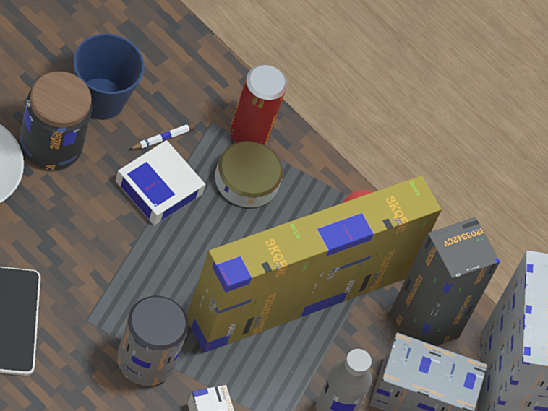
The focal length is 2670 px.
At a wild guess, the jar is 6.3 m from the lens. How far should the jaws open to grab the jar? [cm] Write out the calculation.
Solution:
Distance from the camera ≈ 336.4 cm
Edge pixels: (25, 113), (87, 127)
Apparent size = √((87 - 25)² + (127 - 113)²) = 64 px
Physical size = distance from the camera · apparent size / focal length = 336.4 · 64 / 2670 = 8.1 cm
